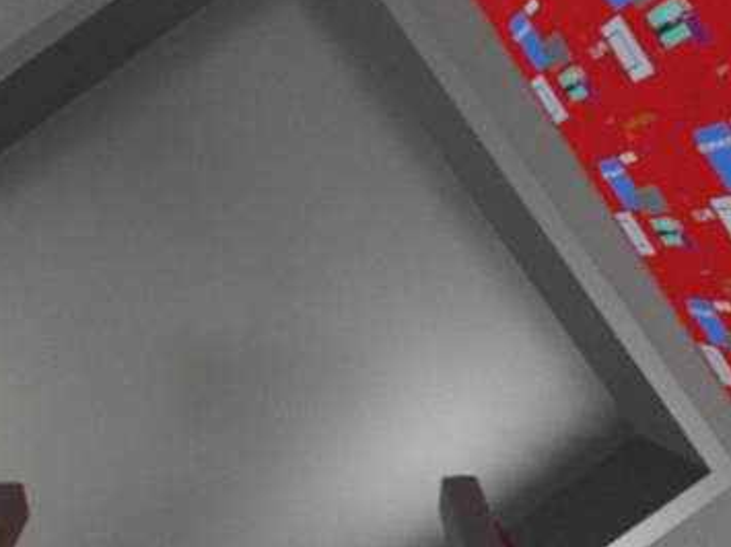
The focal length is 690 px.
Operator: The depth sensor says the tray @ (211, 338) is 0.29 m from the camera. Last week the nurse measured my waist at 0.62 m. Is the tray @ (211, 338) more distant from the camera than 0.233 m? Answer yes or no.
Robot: yes
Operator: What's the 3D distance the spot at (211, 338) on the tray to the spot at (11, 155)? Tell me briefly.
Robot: Straight line: 0.115 m.
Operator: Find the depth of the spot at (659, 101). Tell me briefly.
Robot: It's 1.063 m away.
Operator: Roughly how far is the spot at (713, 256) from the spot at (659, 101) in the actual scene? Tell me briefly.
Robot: Straight line: 0.293 m.
